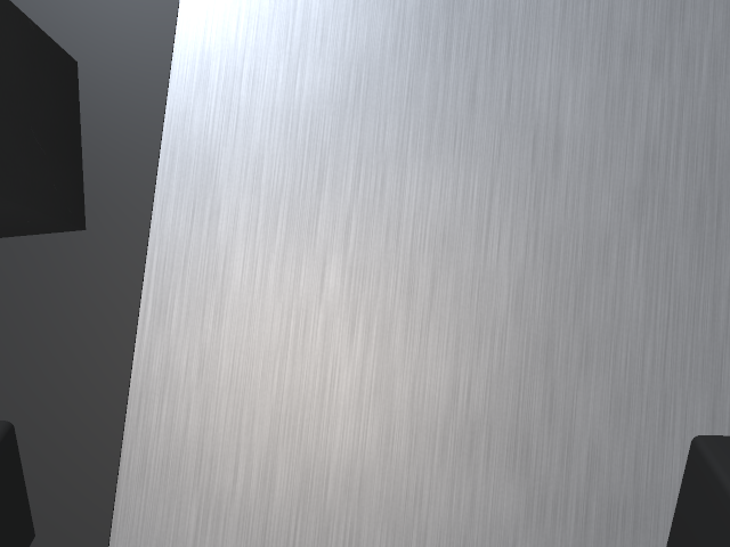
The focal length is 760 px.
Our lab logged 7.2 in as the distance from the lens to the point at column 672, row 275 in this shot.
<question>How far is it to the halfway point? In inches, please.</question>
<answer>3.6 in</answer>
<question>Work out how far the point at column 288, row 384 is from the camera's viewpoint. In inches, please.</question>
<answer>about 7.2 in</answer>
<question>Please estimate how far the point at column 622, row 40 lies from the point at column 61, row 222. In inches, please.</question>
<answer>about 5.6 in</answer>
